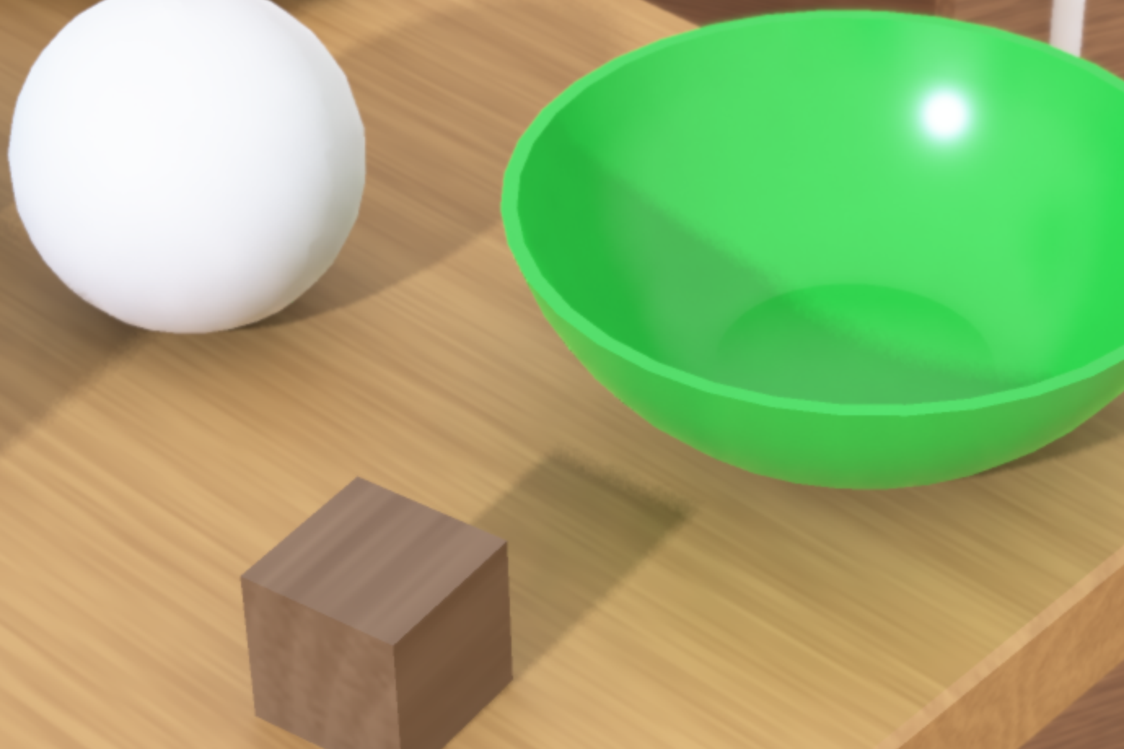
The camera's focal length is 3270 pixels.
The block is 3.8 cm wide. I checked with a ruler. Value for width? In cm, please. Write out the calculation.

Real span = 3.8 cm (given)
Answer: 3.8 cm
